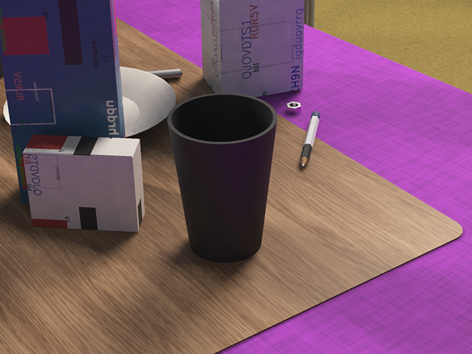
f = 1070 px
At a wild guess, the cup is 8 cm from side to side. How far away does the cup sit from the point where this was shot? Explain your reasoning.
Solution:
True size ≈ 6.9 cm
Endpoints: (179, 185), (270, 169)
Size in pixels = √((270 - 179)² + (185 - 169)²) = 92 px
Distance from the camera = focal length · true size / size in pixels = 1070 · 6.9 / 92 = 80.2 cm
